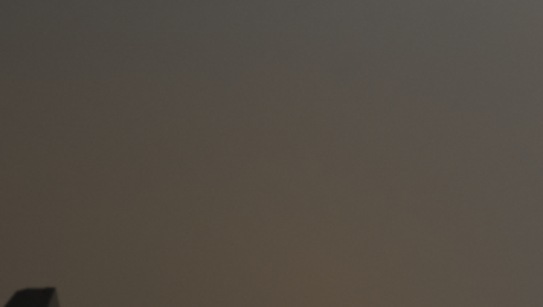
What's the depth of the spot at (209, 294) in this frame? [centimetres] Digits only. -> 45.7
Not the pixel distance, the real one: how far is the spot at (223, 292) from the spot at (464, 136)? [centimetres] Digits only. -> 16.3
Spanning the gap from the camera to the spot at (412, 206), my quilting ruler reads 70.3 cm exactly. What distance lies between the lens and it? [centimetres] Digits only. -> 70.3
